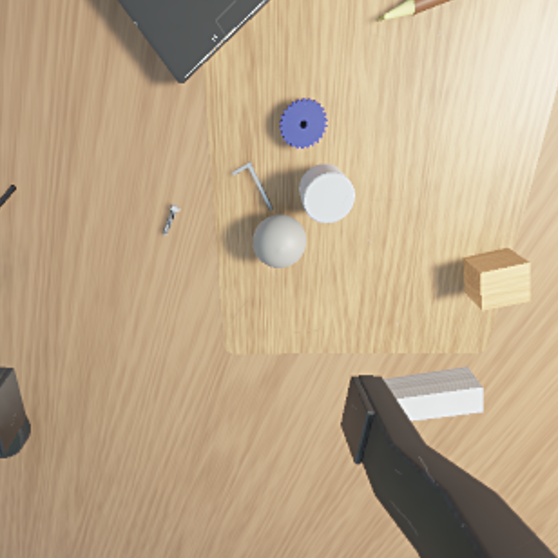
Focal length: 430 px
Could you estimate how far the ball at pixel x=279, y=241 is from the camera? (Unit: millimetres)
334
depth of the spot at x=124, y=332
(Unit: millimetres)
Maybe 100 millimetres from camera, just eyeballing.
409
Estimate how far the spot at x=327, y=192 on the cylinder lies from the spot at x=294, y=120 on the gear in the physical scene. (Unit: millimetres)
58
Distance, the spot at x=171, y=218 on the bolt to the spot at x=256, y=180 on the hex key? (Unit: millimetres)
78
